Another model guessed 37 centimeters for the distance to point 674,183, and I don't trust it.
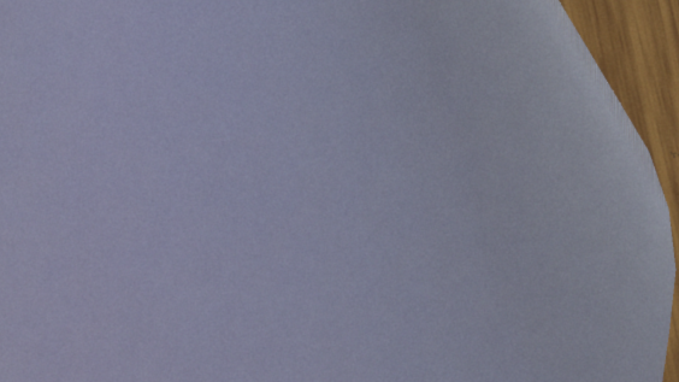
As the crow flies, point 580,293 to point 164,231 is 4 centimeters.
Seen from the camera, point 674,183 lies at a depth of 47 centimeters.
